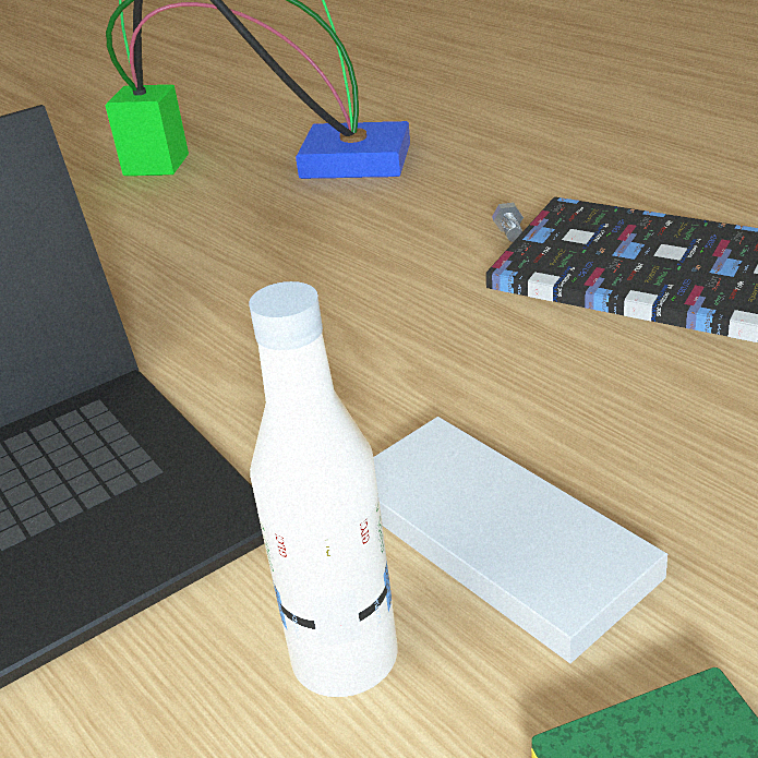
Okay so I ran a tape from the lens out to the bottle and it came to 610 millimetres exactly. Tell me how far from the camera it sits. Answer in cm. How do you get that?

Distance from the camera ≈ 61.0 cm (given)
So the depth is 61.0 cm.
